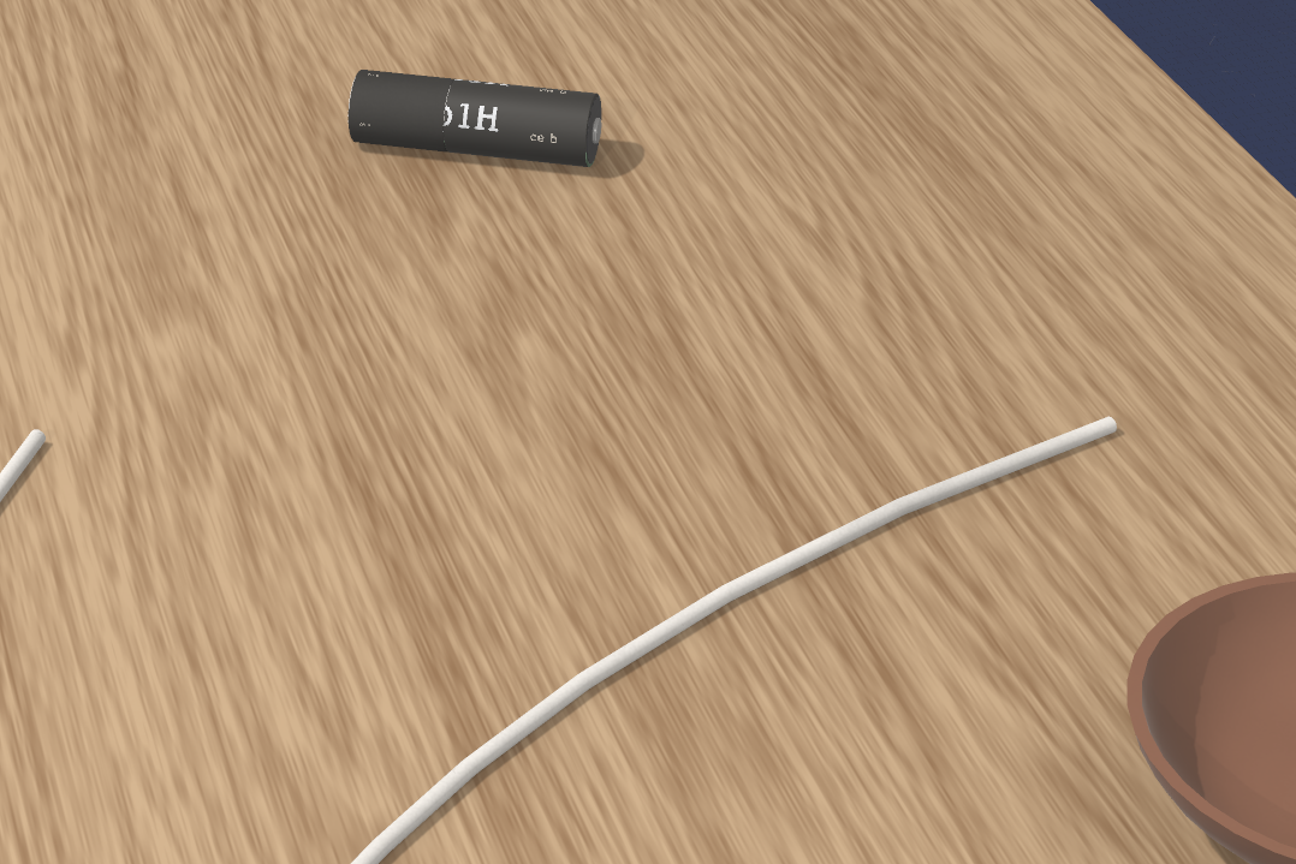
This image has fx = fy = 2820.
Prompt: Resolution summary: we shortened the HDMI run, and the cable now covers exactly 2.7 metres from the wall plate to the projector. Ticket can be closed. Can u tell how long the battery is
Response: 0.072 metres

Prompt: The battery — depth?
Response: 0.796 metres

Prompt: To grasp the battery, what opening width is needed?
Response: 0.02 metres

